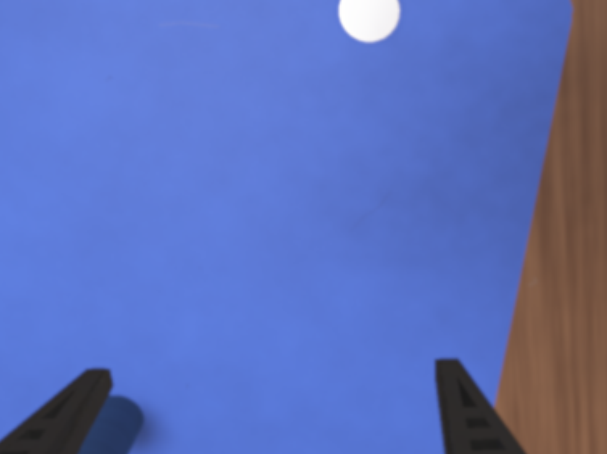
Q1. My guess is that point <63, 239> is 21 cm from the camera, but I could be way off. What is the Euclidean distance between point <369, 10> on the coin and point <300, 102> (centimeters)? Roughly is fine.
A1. about 5 cm

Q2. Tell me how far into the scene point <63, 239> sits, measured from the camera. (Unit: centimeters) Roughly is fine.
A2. about 33 cm

